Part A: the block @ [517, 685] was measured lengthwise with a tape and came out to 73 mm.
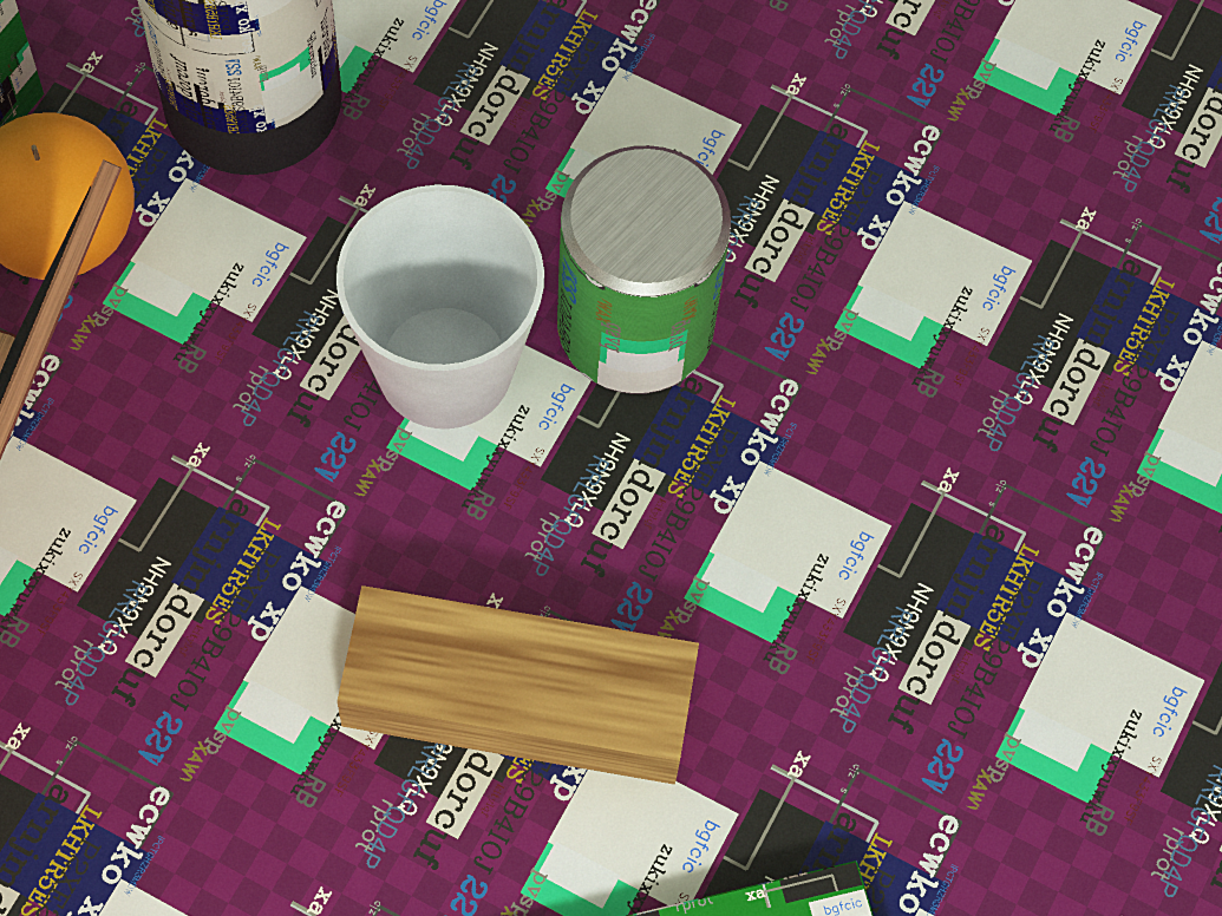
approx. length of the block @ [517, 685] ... 73 mm
